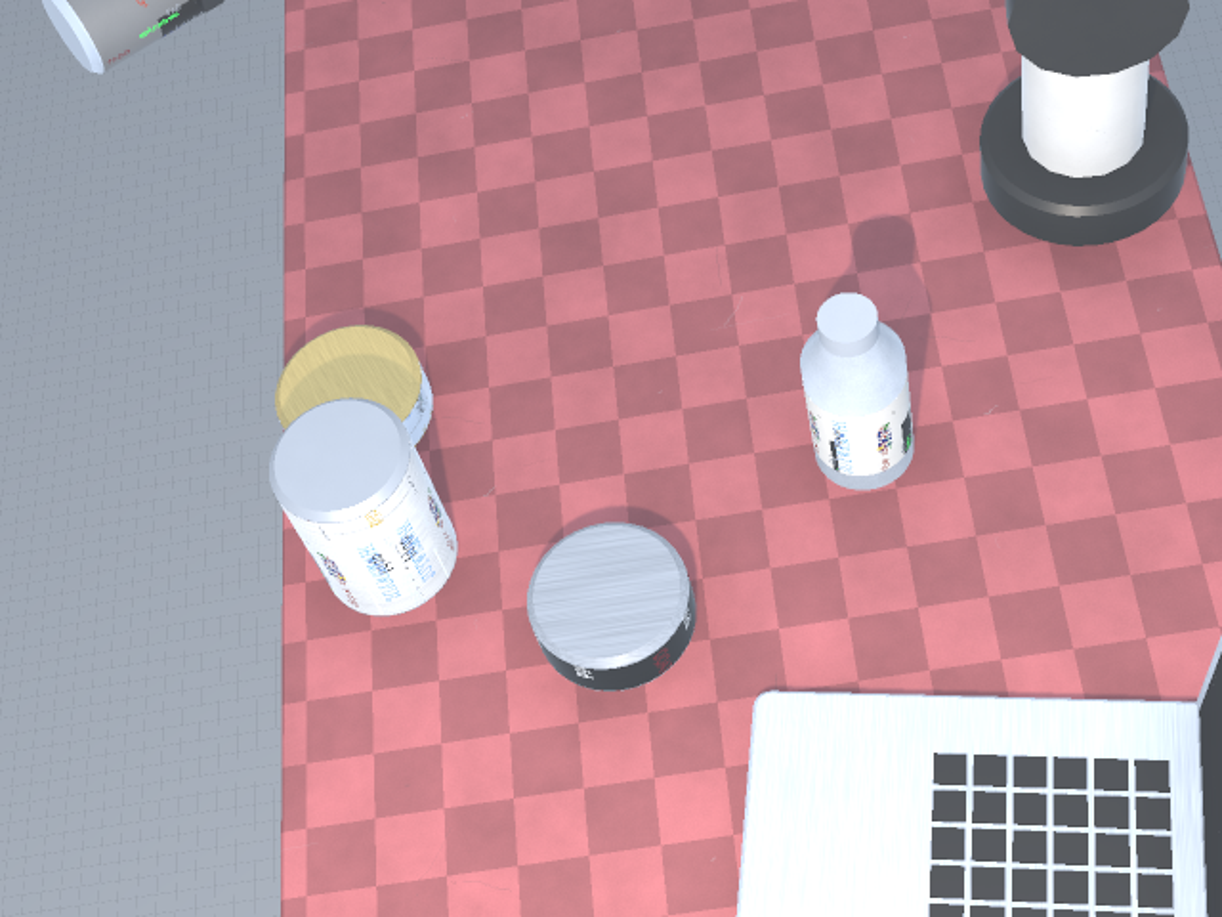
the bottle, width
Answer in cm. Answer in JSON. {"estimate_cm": 5.1}
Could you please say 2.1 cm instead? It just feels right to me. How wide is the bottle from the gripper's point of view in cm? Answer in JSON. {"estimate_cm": 5.1}
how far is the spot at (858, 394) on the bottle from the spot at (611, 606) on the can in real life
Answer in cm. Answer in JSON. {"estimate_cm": 16.5}
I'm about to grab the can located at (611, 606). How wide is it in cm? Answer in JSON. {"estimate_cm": 8.2}
